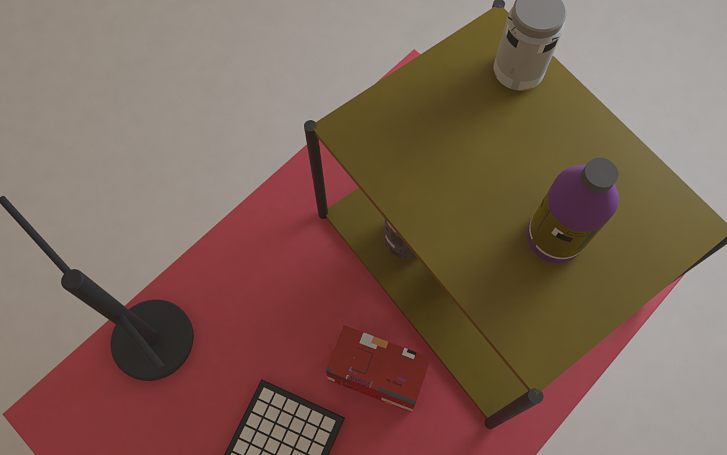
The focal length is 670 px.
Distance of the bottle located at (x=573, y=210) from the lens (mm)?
Looks like 633 millimeters.

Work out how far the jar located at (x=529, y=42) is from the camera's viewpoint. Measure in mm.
It's 735 millimeters away.

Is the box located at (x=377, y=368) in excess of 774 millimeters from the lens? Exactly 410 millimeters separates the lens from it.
No.

